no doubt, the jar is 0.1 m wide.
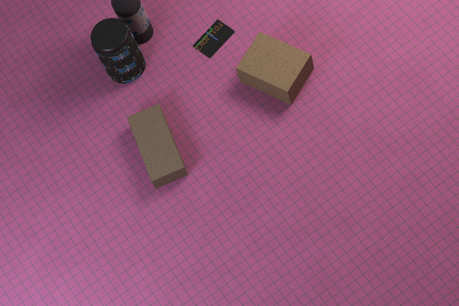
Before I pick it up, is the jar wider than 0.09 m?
Yes
